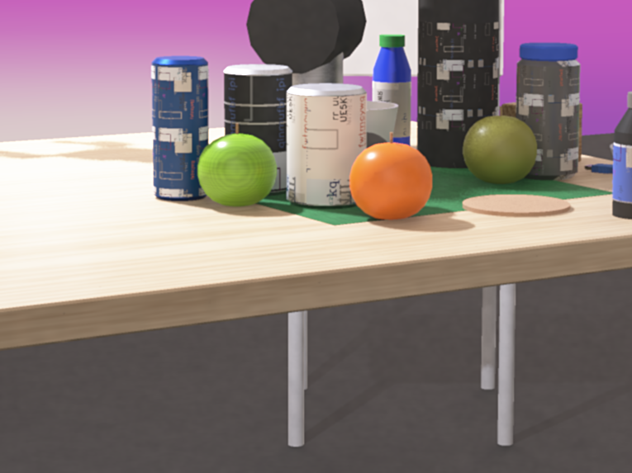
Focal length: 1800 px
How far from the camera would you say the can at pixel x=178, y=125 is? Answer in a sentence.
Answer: The z-distance from the camera to the can at pixel x=178, y=125 is 1.68 m.
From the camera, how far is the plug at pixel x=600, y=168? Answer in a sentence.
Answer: Relative to the camera, the plug at pixel x=600, y=168 sits at a depth of 1.9 m.
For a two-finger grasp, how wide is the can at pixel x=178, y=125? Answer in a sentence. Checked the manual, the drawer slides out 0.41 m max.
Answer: The width across the can at pixel x=178, y=125 works out to 0.05 m.
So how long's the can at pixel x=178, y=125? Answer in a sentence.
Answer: The true length of the can at pixel x=178, y=125, not its pixel size, is 0.14 m.
